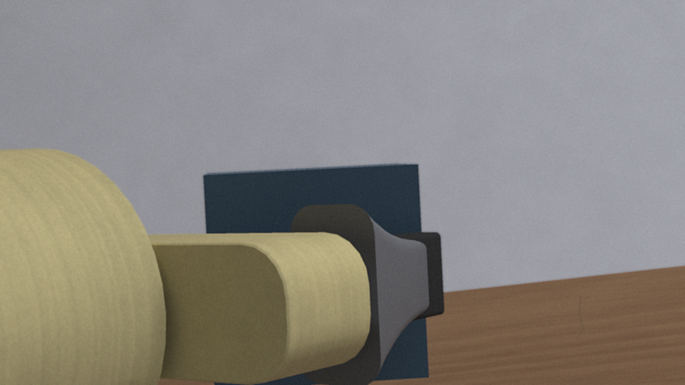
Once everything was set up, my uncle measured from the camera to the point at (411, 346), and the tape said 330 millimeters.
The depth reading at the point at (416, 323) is 330 millimeters.
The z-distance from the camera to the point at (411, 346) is 330 millimeters.
